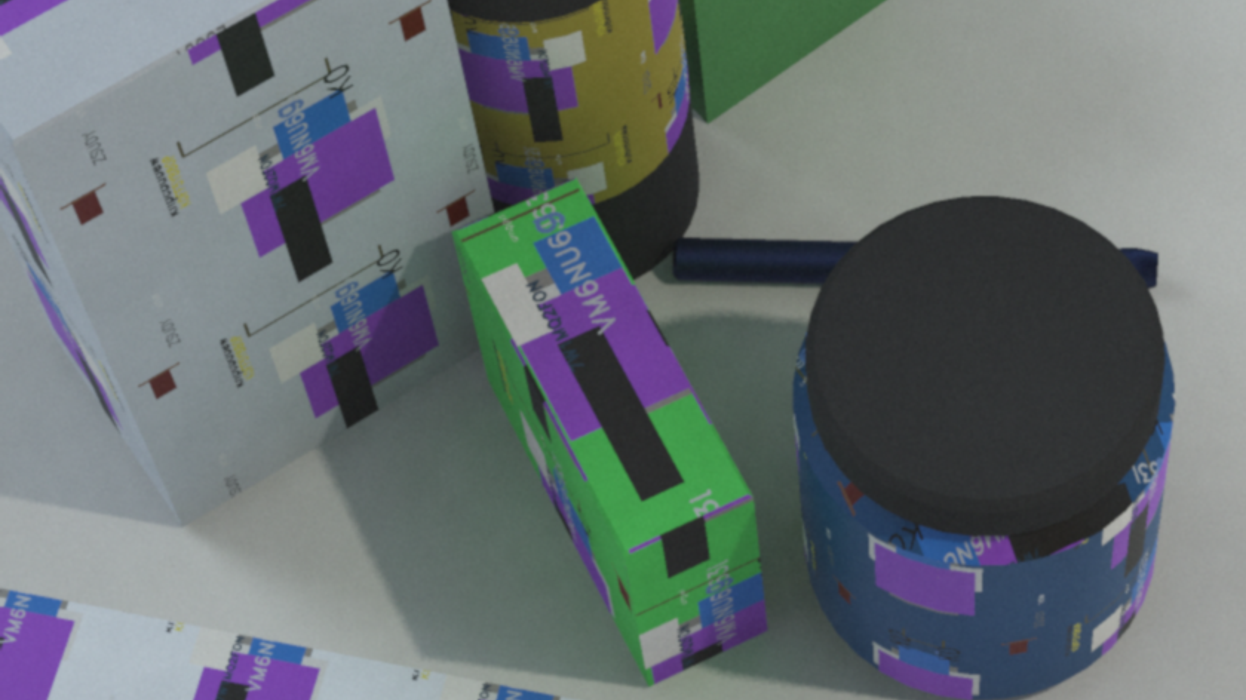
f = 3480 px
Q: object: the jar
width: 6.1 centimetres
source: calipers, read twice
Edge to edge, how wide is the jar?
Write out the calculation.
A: Actual span ≈ 6.1 cm, as given
No estimate is needed, so the answer is 6.1 cm.
